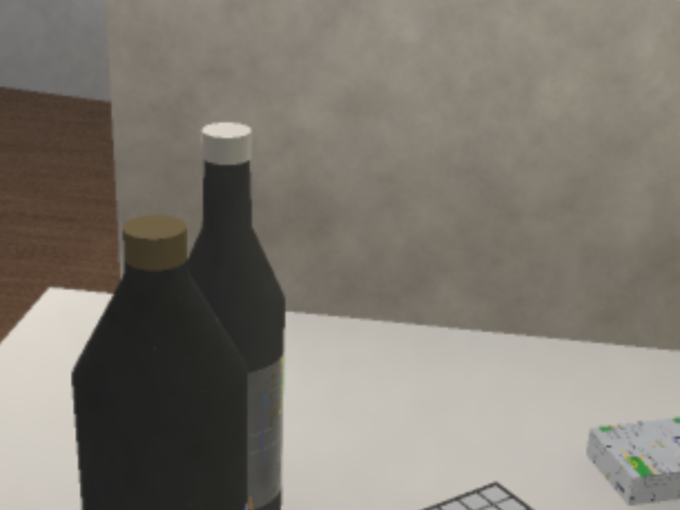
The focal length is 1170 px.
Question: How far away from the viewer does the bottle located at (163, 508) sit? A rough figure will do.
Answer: 0.57 m

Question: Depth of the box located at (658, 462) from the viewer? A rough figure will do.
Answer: 0.9 m

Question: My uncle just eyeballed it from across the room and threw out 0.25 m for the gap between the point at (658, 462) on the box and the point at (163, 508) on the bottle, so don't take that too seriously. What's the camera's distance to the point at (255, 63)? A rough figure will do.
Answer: 1.35 m

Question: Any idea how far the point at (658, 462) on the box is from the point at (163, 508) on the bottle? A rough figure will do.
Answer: 0.47 m

